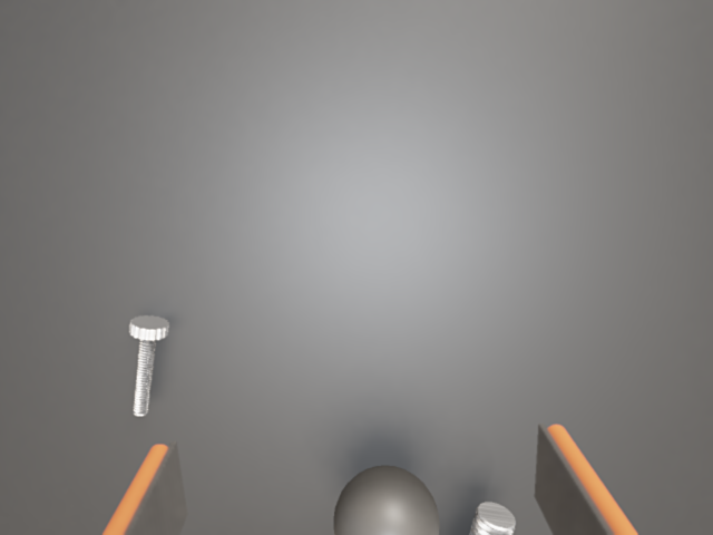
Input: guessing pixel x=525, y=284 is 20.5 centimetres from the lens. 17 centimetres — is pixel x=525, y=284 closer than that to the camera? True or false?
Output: False.
